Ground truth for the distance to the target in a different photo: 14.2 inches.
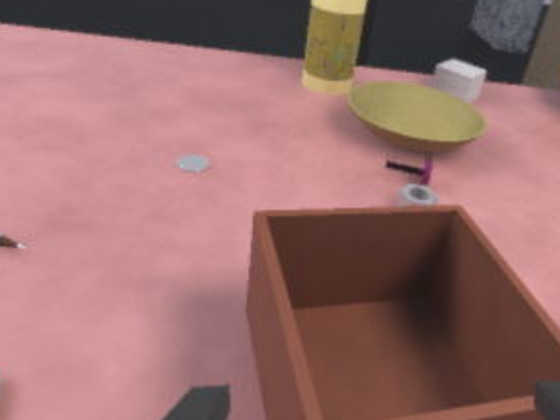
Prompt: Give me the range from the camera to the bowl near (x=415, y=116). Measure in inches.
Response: about 20.8 inches

